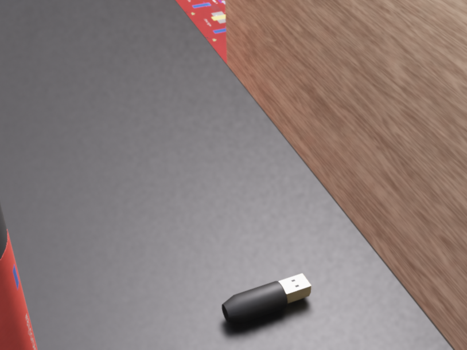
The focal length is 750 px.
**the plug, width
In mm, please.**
12 mm

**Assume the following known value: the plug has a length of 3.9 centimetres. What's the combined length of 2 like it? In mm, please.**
78 mm

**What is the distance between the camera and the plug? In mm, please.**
306 mm

